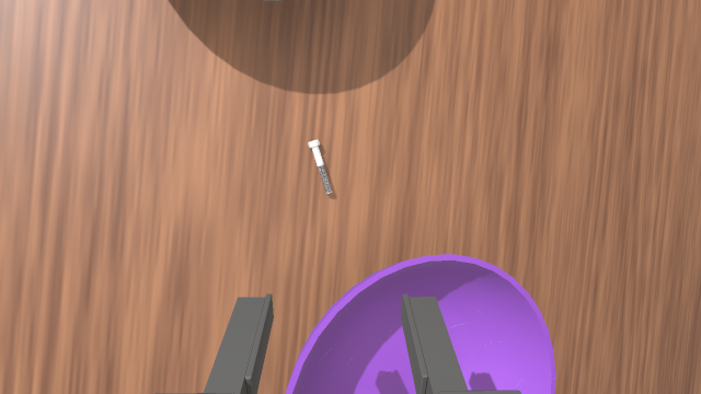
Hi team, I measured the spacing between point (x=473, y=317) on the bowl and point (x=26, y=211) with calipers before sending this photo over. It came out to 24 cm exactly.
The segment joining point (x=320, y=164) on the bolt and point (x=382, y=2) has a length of 10.2 cm.
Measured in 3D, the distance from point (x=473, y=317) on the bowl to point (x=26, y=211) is 24 cm.
